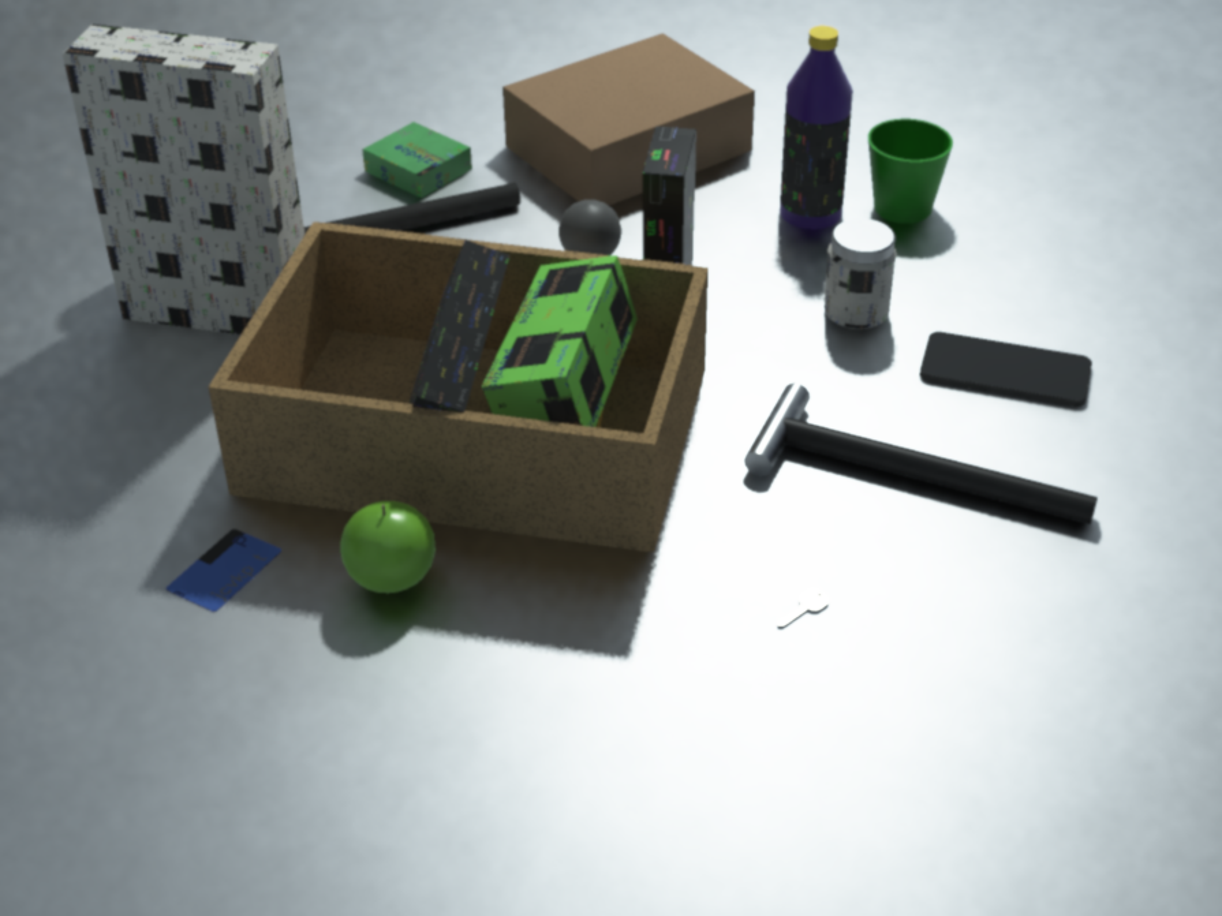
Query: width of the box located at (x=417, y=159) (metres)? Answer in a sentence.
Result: The true width of the box located at (x=417, y=159) is 0.1 meters.
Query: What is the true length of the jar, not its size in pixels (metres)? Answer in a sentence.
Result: The longest visible dimension of the jar is 0.11 meters.
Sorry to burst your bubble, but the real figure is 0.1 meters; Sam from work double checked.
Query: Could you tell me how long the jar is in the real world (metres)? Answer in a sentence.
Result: The true length of the jar, not its pixel size, is 0.1 meters.
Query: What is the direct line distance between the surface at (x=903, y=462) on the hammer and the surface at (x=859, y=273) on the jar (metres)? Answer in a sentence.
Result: A straight line from the surface at (x=903, y=462) on the hammer to the surface at (x=859, y=273) on the jar would be 0.21 meters long.
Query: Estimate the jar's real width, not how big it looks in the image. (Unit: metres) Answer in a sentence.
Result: In reality, the jar is 0.06 meters wide.
